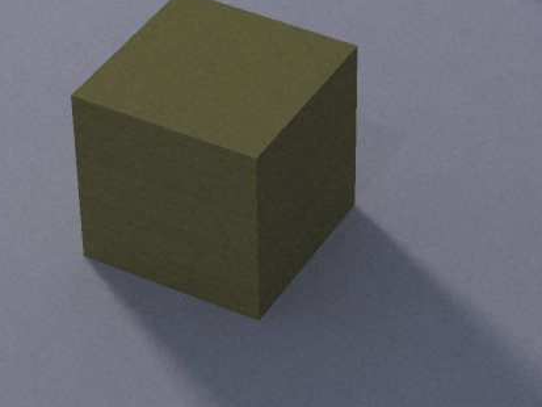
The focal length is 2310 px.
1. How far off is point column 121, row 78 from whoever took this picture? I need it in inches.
I'd say 23.4 inches.
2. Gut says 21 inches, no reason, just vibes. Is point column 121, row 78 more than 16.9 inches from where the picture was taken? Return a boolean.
True
